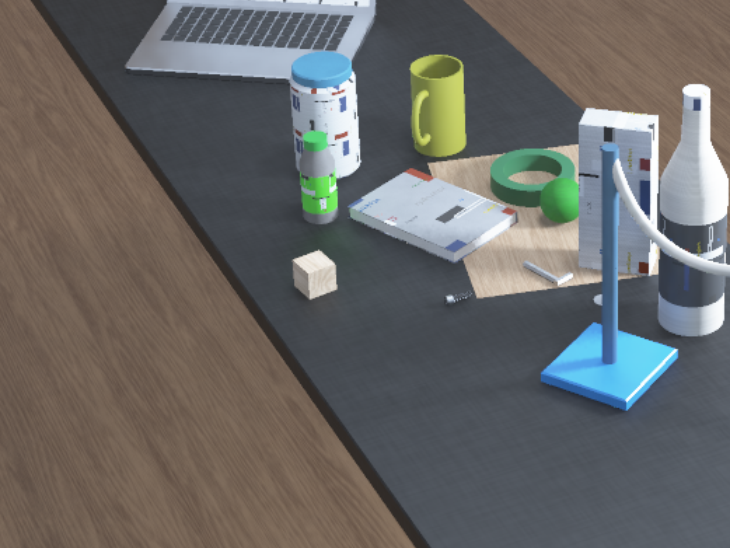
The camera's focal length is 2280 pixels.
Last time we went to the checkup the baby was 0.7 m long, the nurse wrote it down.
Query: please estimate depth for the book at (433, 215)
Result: 2.86 m
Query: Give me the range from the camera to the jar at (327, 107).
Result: 2.91 m
